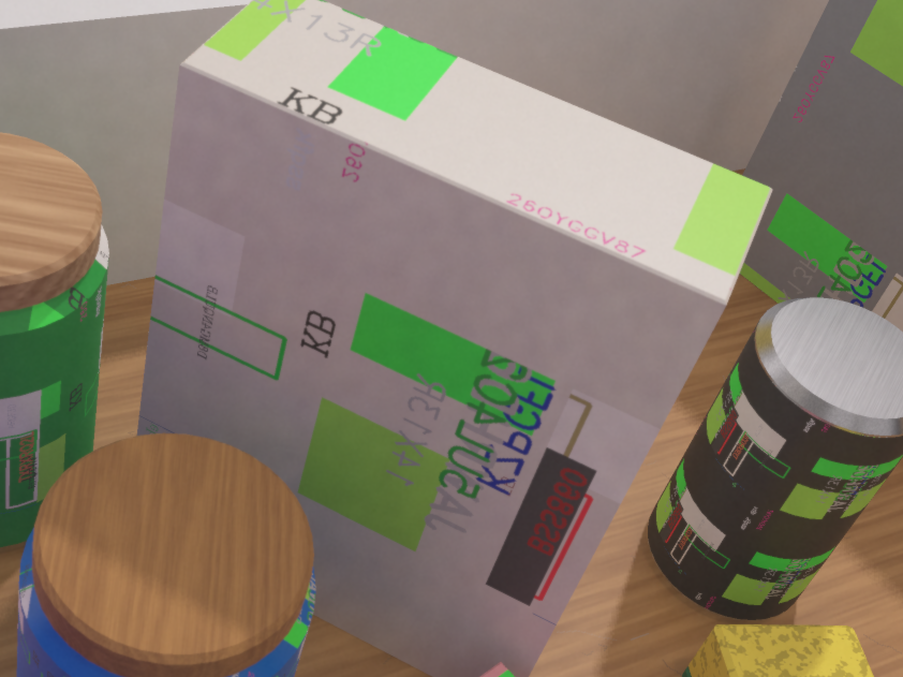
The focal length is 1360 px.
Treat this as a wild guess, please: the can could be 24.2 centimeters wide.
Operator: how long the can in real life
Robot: roughly 13.2 centimeters
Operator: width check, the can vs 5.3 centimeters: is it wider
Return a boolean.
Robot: true
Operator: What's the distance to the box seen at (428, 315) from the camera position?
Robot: roughly 39.2 centimeters
